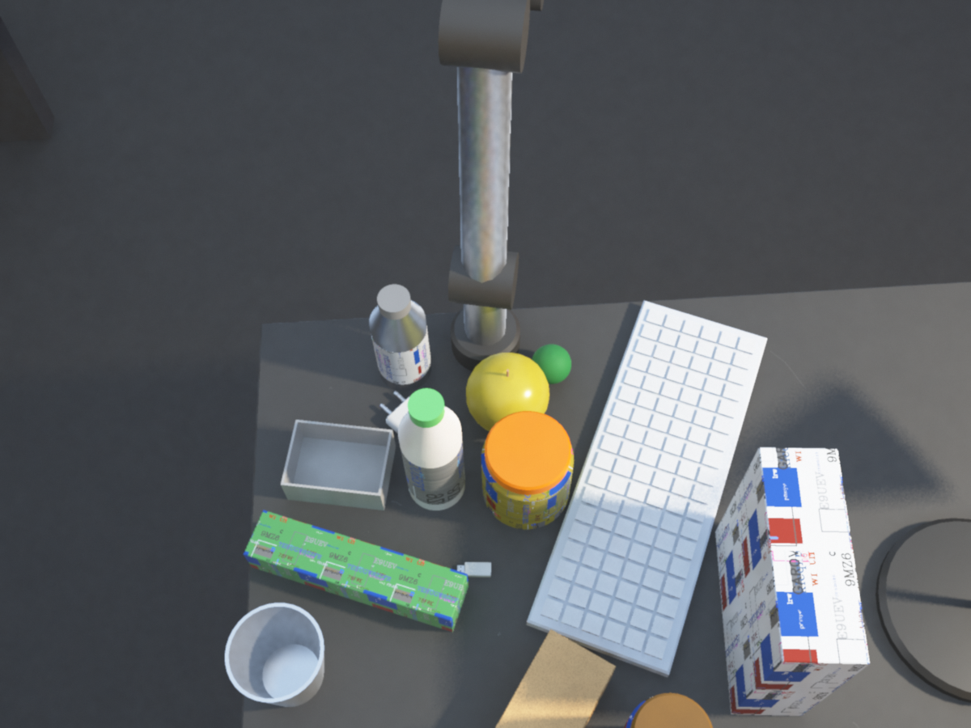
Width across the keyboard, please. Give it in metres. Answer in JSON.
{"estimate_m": 0.128}
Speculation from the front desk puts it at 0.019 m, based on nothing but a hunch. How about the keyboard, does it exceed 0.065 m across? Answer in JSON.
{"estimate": true}
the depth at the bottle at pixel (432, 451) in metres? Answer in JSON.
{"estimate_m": 0.885}
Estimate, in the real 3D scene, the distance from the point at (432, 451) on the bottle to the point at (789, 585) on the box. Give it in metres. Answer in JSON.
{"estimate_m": 0.305}
